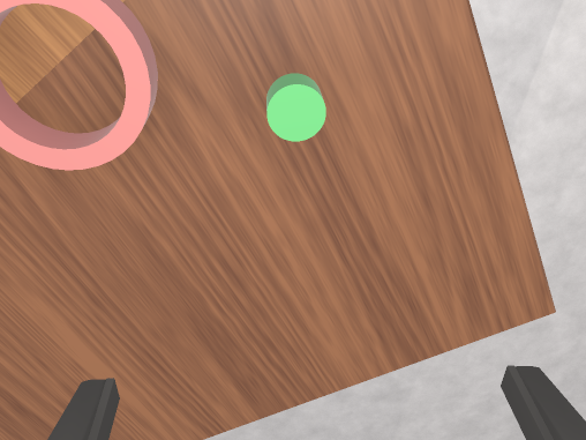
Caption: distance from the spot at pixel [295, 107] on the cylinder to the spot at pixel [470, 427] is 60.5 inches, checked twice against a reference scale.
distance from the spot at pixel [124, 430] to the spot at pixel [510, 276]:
13.5 inches
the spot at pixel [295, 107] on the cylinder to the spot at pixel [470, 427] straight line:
60.5 inches
